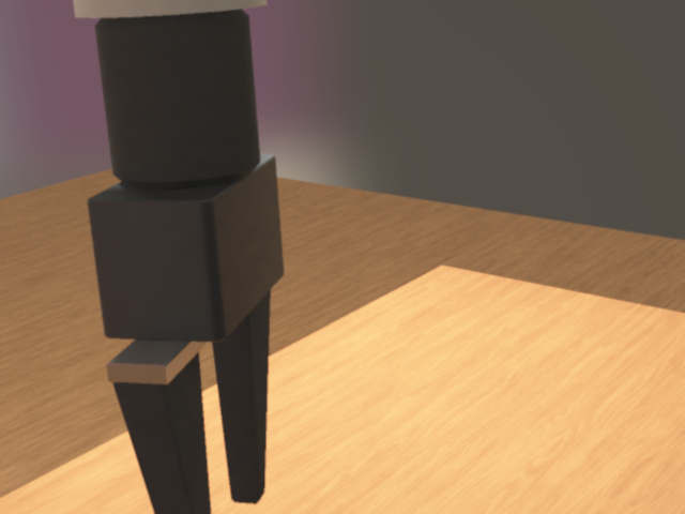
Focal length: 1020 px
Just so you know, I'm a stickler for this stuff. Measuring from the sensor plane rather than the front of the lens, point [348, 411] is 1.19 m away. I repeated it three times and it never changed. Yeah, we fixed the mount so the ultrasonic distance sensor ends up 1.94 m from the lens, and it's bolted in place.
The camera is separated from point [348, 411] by 1.19 m.
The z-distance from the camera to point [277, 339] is 3.63 m.
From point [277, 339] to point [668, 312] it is 2.31 m.
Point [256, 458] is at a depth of 0.37 m.
